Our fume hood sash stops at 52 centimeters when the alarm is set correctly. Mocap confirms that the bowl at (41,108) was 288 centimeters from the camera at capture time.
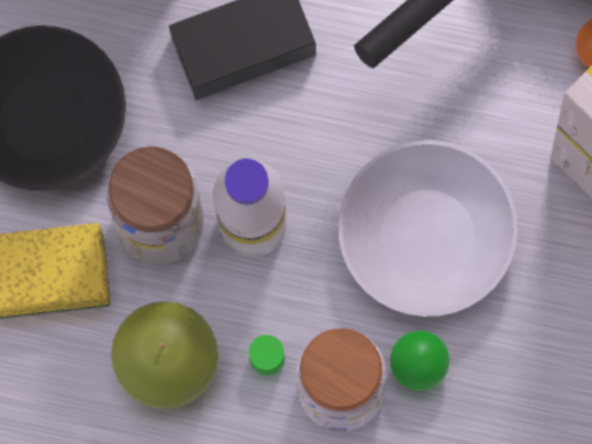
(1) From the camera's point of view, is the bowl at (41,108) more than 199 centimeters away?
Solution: Yes.
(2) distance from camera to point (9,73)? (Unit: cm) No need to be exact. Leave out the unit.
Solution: 288
